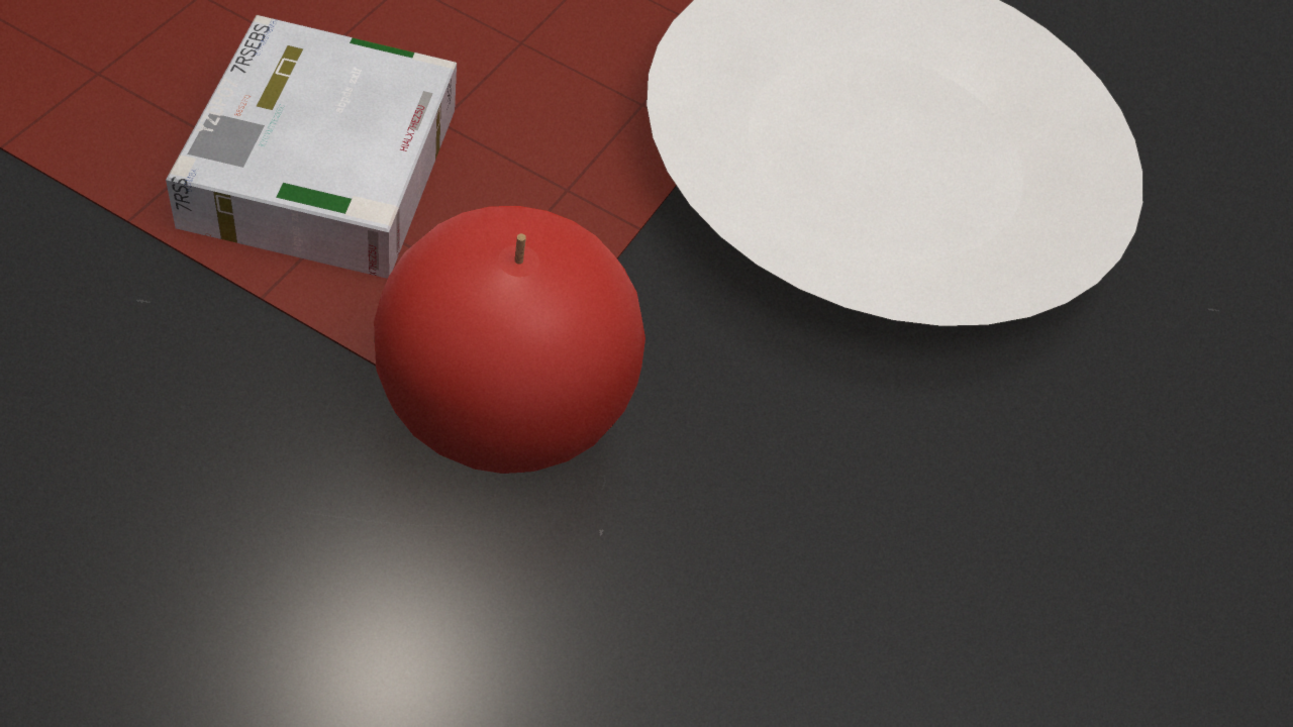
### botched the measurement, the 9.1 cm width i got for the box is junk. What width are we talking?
Around 7.9 cm

